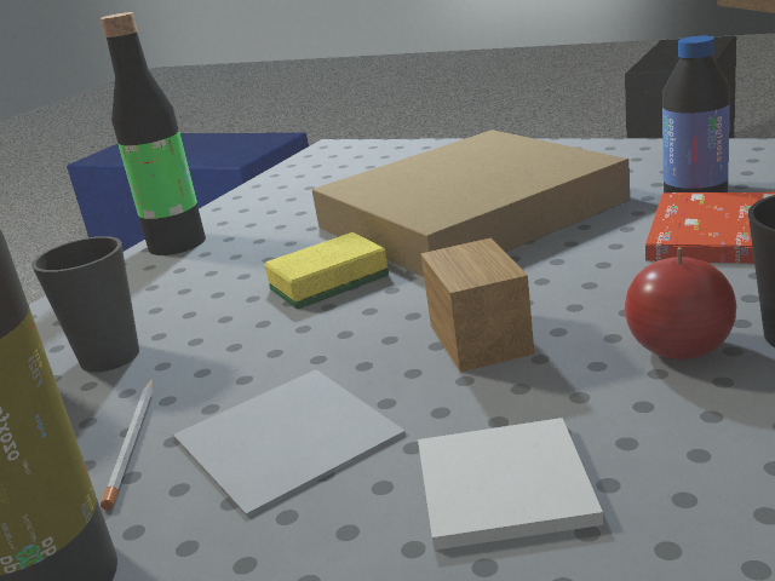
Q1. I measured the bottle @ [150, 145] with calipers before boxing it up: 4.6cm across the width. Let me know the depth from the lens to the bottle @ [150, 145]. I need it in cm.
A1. Approximately 65.4cm.

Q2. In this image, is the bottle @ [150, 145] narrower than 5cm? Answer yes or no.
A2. Yes.

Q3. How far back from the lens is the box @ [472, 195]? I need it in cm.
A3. Approximately 61.4cm.

